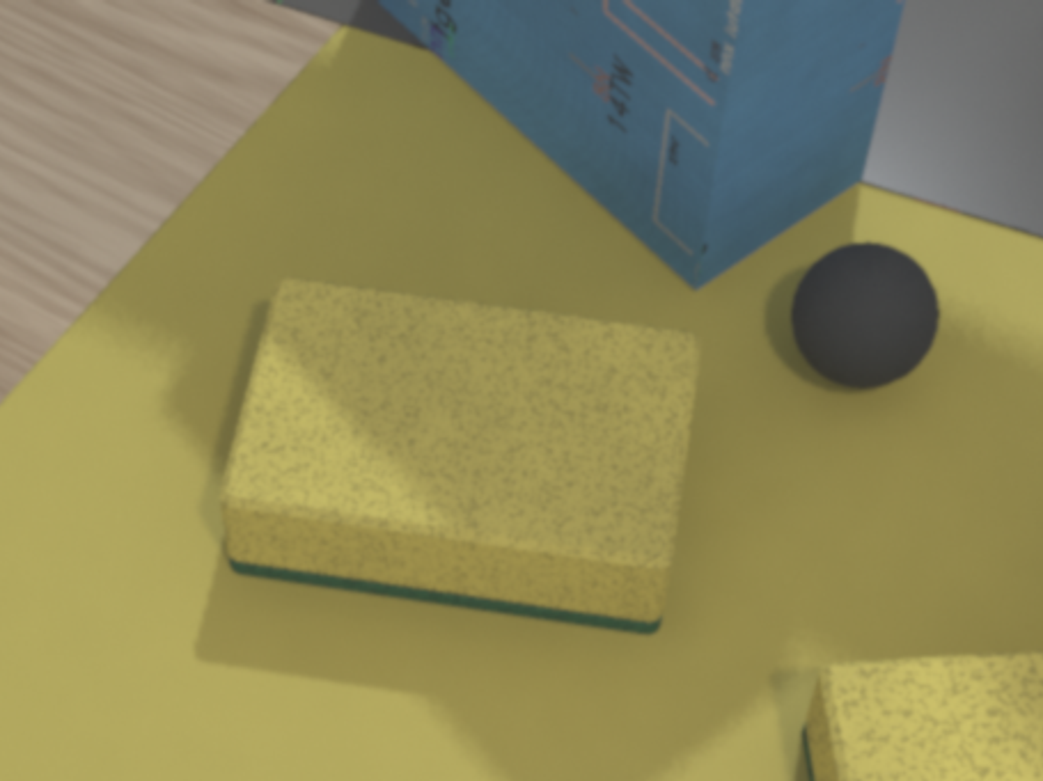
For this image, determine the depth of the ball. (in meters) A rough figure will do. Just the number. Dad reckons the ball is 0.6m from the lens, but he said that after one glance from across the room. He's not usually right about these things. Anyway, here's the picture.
0.59
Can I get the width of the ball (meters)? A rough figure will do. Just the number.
0.04
